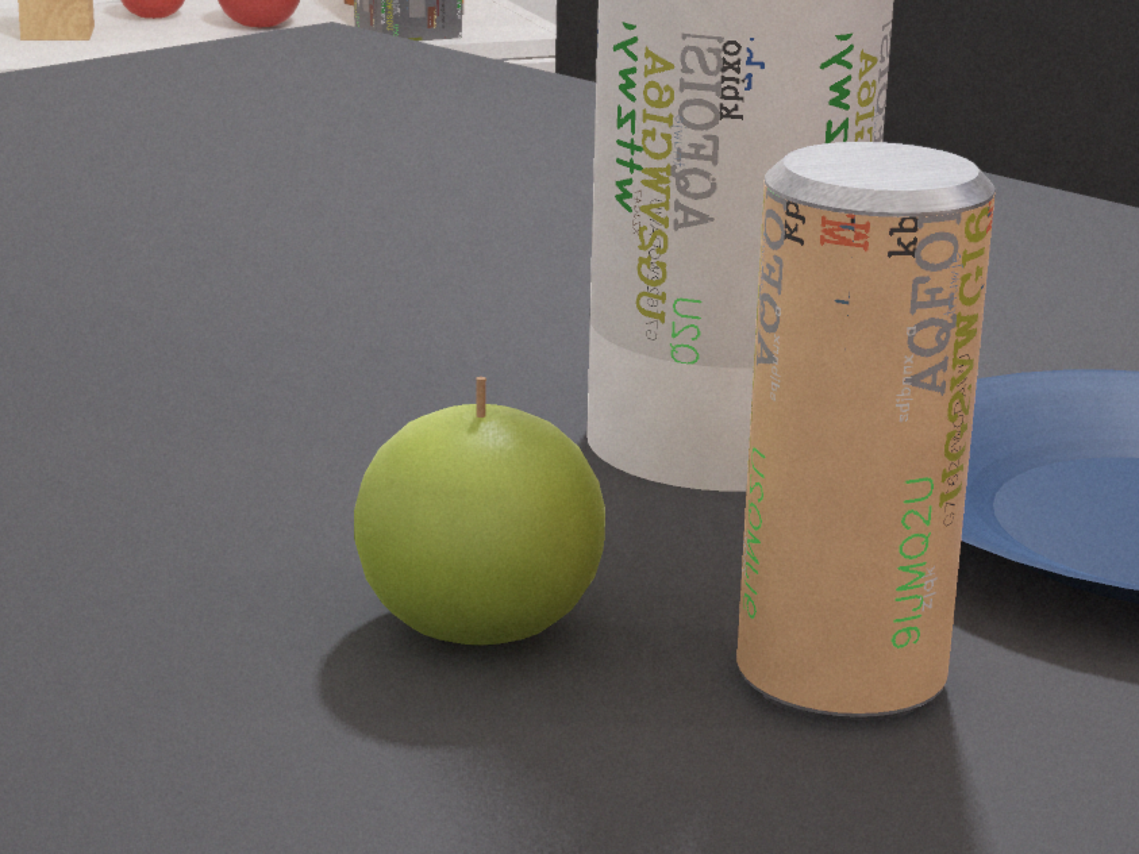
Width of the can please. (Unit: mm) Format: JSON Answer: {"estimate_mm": 52}
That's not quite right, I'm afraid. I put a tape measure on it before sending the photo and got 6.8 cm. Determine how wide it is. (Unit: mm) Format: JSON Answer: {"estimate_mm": 68}
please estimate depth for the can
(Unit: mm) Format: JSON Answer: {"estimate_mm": 667}
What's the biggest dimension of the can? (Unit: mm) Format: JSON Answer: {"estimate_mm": 182}
